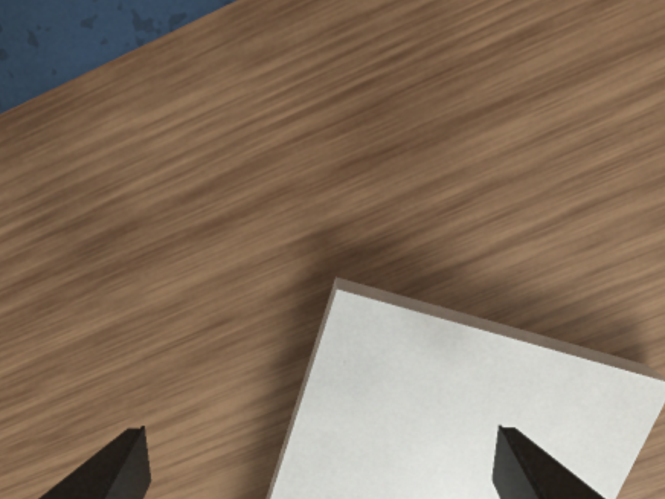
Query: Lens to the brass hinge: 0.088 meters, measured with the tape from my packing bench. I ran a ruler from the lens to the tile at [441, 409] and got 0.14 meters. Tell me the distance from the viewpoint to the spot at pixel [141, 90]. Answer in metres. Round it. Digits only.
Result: 0.13
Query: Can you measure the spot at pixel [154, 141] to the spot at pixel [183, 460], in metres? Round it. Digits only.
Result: 0.1
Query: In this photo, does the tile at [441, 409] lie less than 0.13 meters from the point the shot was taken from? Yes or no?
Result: No.
